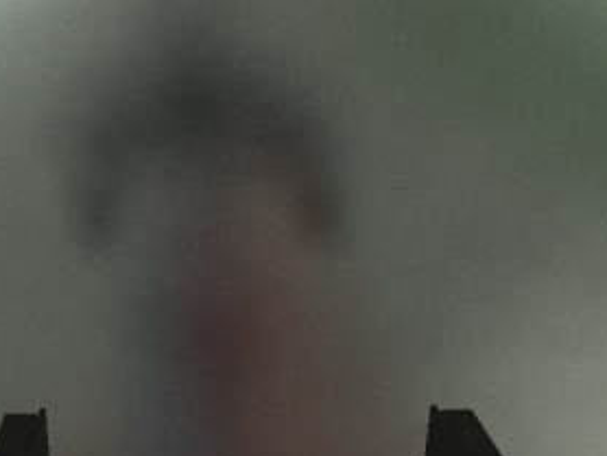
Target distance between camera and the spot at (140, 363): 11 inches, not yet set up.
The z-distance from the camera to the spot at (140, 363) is 6.7 inches.
